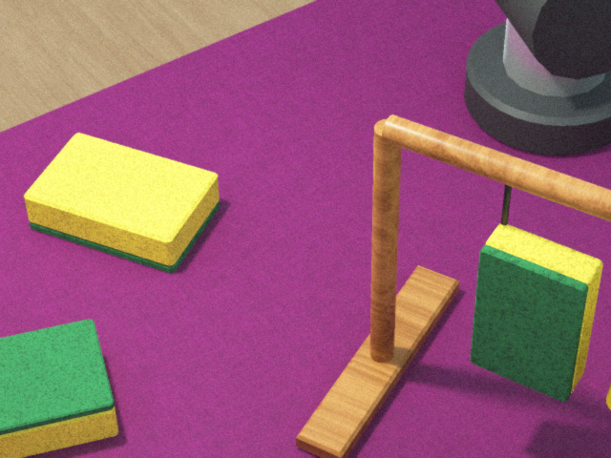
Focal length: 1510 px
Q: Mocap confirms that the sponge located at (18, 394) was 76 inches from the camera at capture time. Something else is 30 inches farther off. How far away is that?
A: Going by the figure you gave, it's 106 inches.
